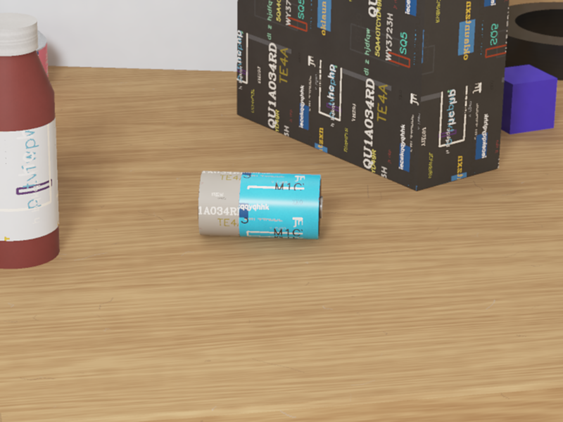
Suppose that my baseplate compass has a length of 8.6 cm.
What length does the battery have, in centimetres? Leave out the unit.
6.3
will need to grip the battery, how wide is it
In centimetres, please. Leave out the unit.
3.2
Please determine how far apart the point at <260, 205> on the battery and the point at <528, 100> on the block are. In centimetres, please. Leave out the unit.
24.6
